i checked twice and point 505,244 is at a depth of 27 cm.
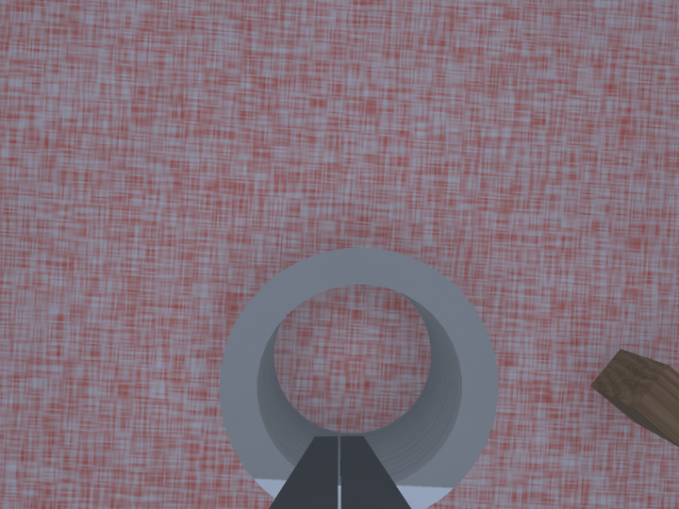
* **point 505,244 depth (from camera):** 27 cm
